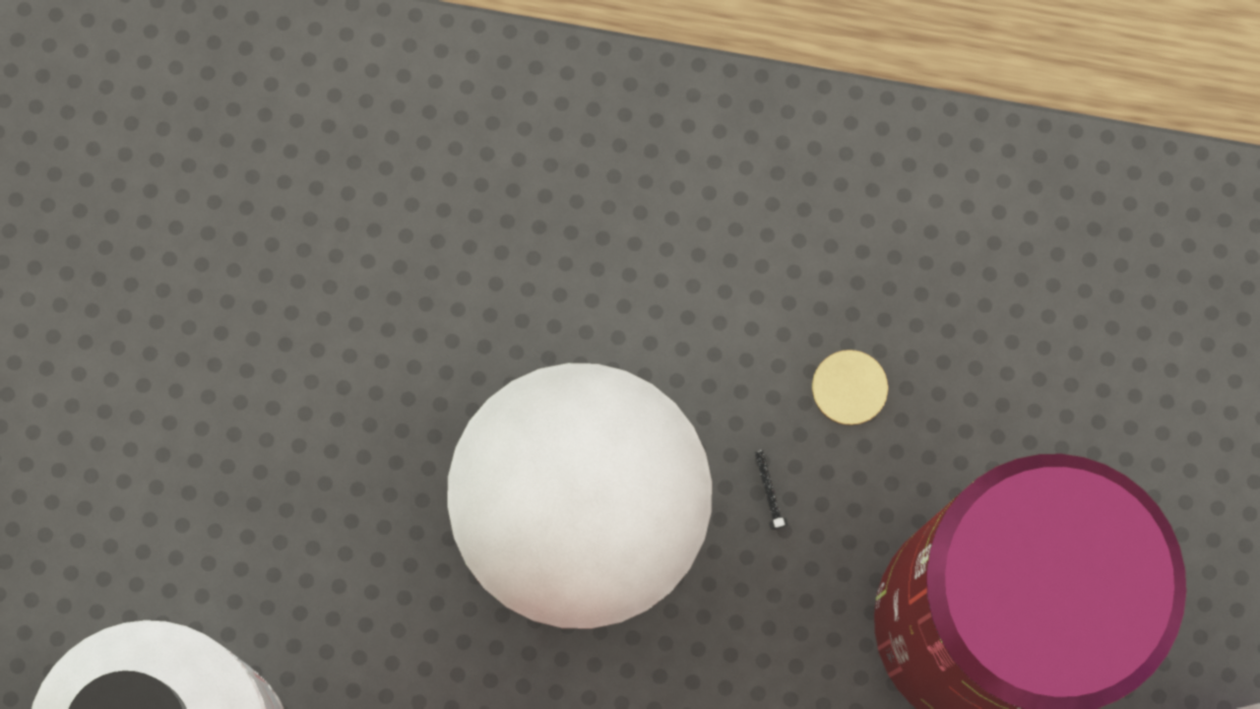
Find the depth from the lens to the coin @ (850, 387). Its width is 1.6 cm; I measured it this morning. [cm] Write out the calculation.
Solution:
Real size: about 1.6 cm (as stated)
Edges: (819, 367), (881, 408)
Apparent size = sqrt((881 - 819)^2 + (408 - 367)^2) = 74 px
Focal length: about 2900 px
Depth = focal length * real size / apparent size = 2900 * 1.6 / 74 = 62.7 cm
